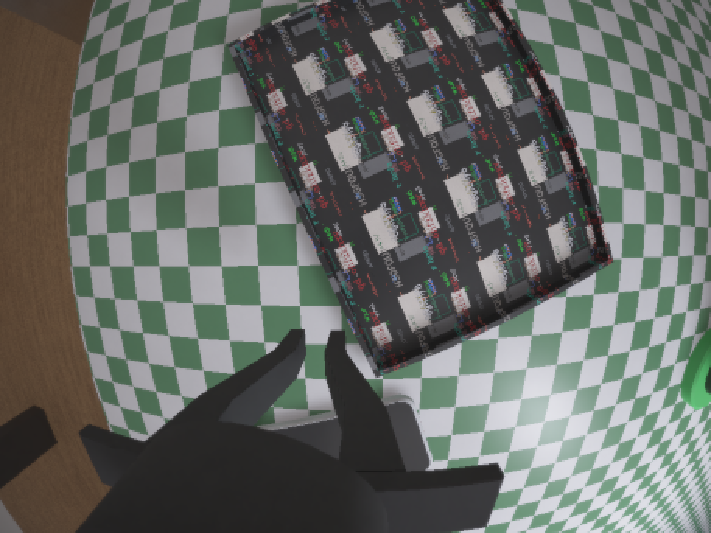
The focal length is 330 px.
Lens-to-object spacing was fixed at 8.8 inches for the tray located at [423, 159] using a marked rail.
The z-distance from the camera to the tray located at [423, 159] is 8.8 inches.
